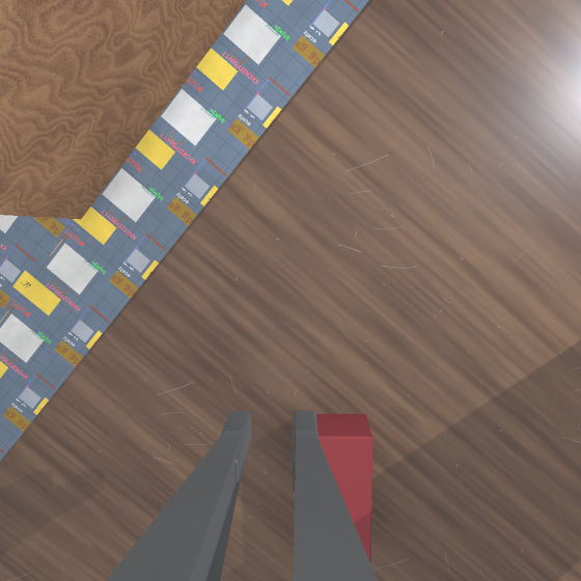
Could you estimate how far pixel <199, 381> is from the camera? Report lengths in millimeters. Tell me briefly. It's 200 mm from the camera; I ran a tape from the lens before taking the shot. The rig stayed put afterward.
That's 200 mm.
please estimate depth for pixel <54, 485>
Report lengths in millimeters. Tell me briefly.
It's 210 mm away.
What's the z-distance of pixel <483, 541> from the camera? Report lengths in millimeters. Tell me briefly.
203 mm from the camera.
